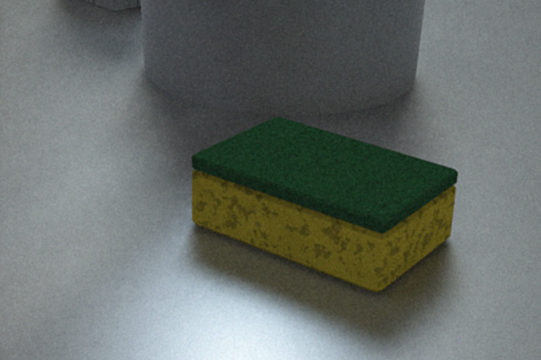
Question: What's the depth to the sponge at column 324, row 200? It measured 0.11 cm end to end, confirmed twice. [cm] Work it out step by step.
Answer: 0.11 cm can't be right, so I'll go by the picture.
Physical size ~ 10.9 cm
Opposite edges: (192, 164), (445, 239)
Size in pixels = sqrt((445 - 192)**2 + (239 - 164)**2) = 264 px
Focal length ~ 1020 px
Distance from the camera = focal length * physical size / size in pixels = 1020 * 10.9 / 264 = 42.1 cm
